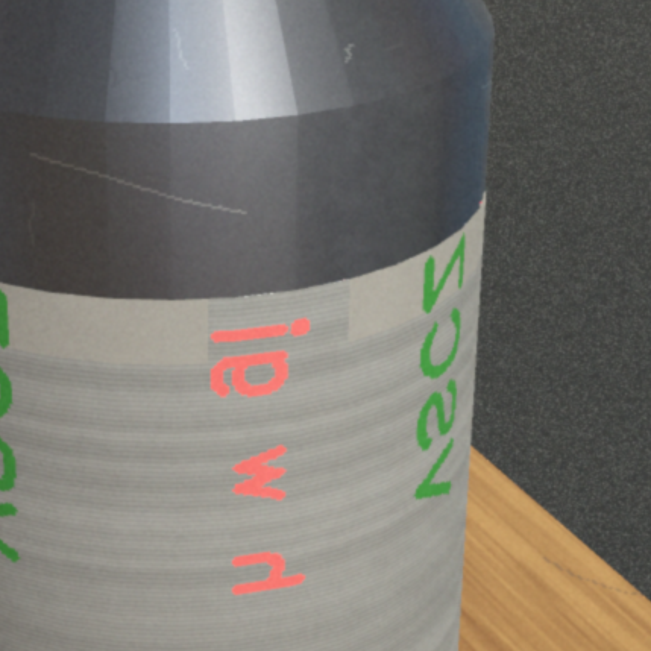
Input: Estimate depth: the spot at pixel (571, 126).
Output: Roughly 102.7in.
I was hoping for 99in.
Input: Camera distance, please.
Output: Roughly 102.7in.
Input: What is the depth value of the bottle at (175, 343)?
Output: Roughly 7.2in.
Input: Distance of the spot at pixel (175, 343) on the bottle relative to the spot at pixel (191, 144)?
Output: Roughly 0.8in.
